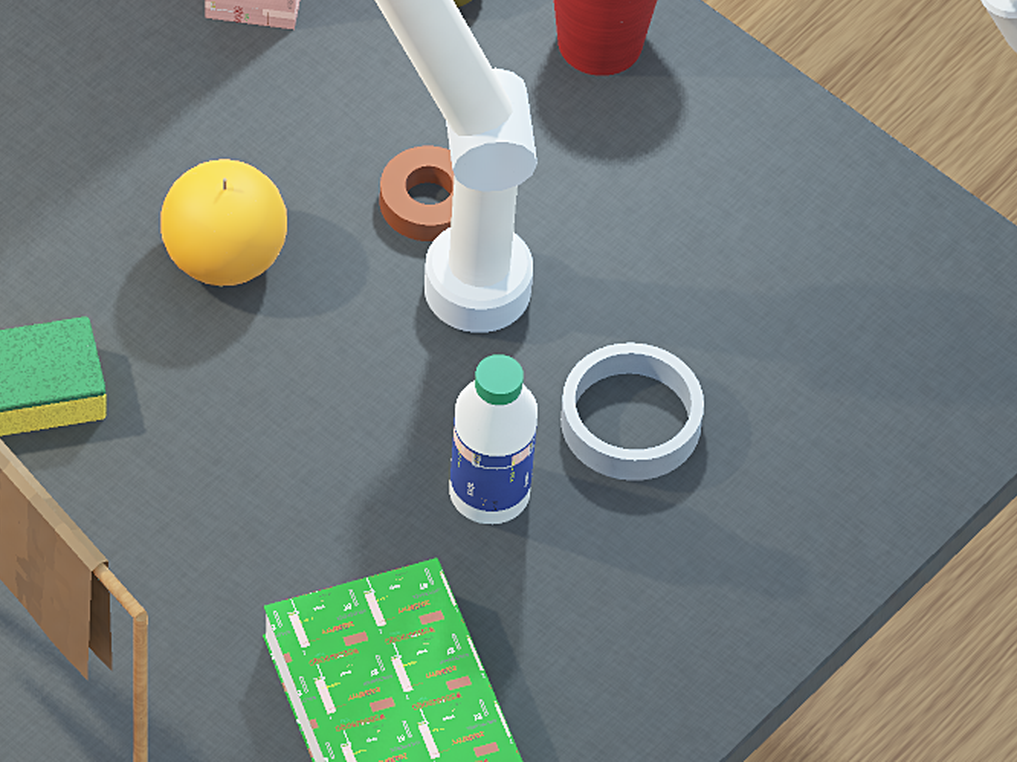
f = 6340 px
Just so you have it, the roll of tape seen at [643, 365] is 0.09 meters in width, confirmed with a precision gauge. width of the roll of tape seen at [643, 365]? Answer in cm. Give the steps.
Actual size = 9.0 cm (your figure)
So the width is 9.0 cm.
